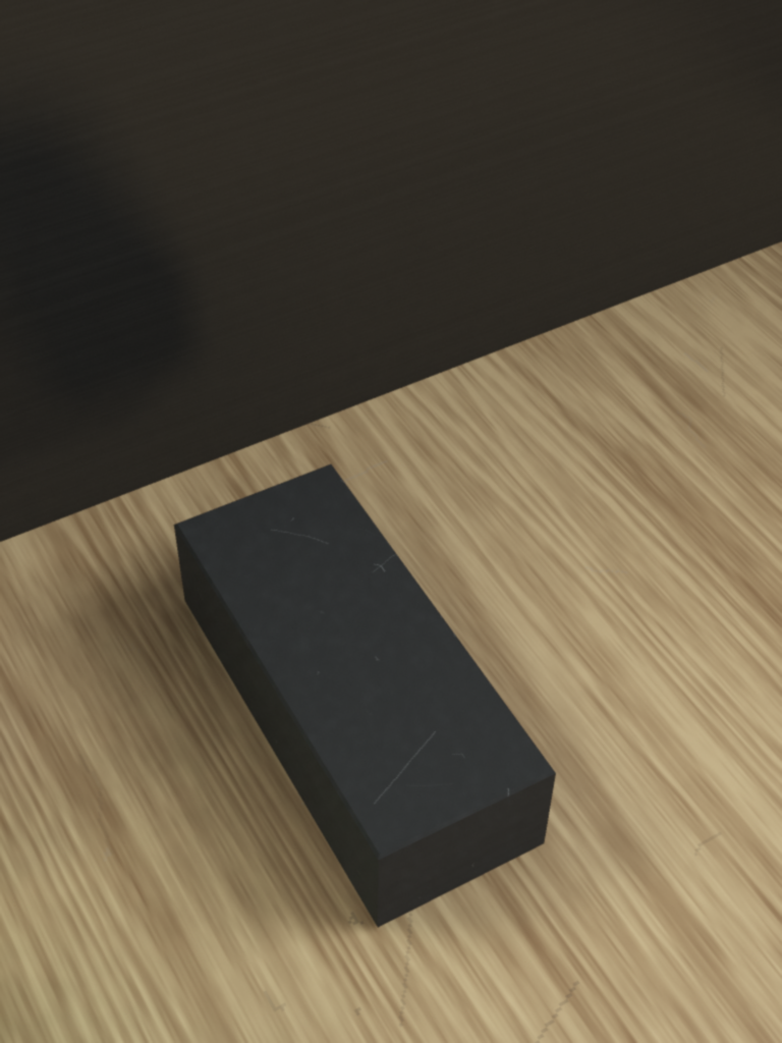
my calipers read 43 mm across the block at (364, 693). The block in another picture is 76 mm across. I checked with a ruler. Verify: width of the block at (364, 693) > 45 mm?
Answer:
no
